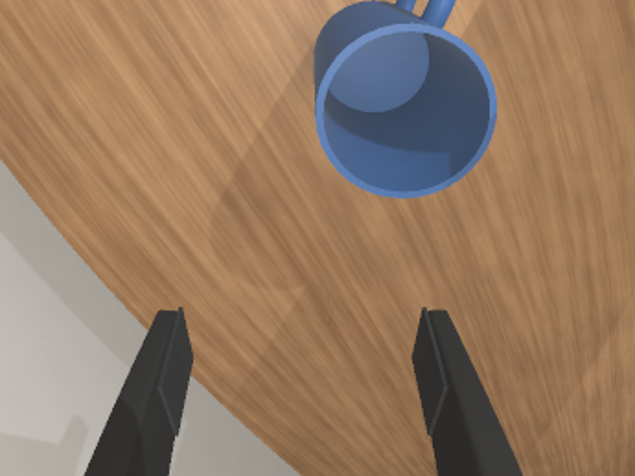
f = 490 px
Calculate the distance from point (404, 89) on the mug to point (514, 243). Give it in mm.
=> 148 millimeters.
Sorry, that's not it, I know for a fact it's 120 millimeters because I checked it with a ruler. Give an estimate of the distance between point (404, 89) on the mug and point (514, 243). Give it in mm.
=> 120 millimeters.
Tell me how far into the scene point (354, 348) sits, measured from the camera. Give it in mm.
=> 321 millimeters.
